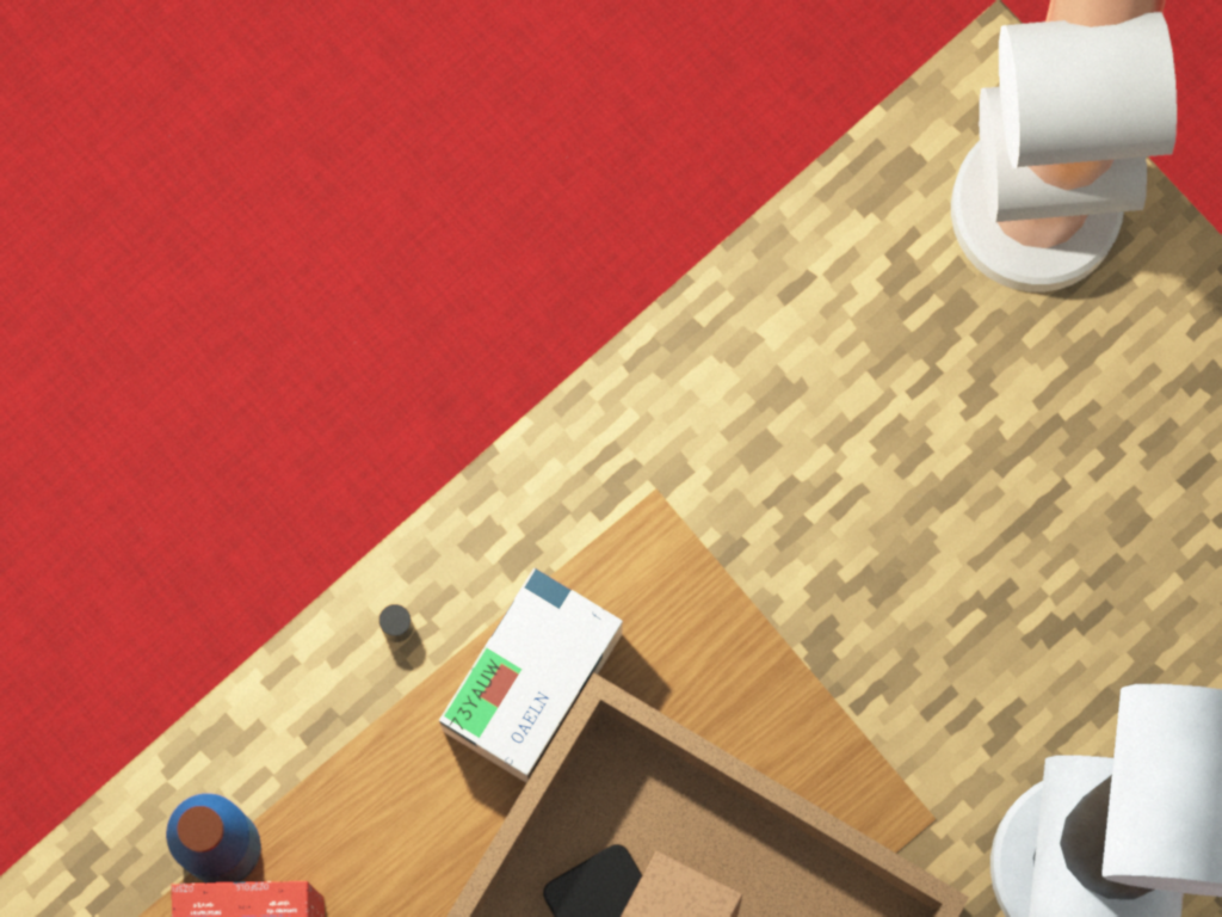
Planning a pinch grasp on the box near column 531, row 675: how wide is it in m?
0.07 m
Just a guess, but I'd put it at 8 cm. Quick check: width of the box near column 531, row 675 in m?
0.07 m
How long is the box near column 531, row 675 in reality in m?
0.13 m
